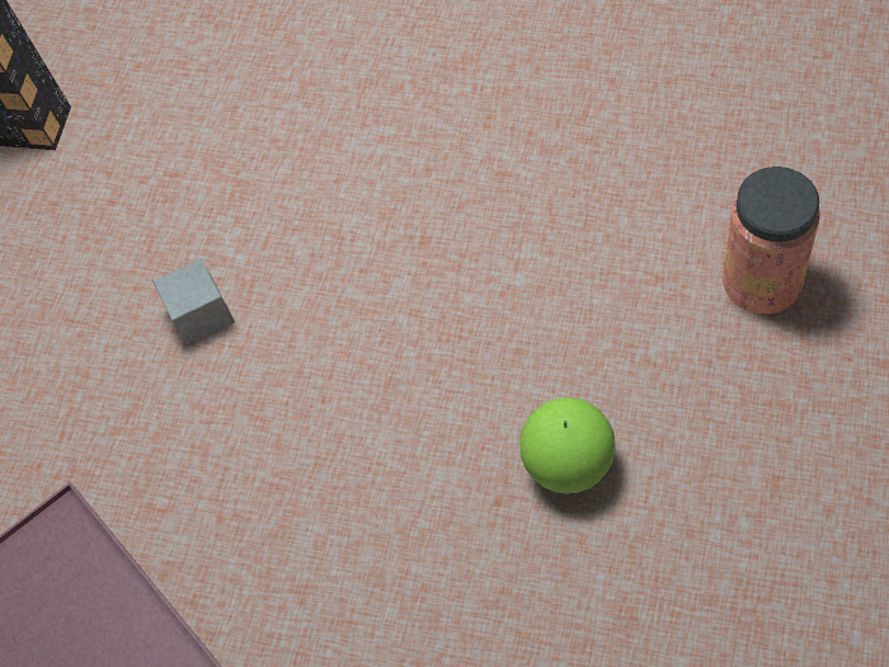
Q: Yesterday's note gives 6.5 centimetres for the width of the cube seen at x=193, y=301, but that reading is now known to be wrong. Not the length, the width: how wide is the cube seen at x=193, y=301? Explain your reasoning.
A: Depth ≈ 111.3 cm
Edge pixels: (168, 314), (217, 290)
Size in the image = √((217 - 168)² + (314 - 290)²) = 55 px
Focal length ≈ 1260 px
Actual size = depth × size in the image / focal length = 111.3 × 55 / 1260 = 4.9 cm
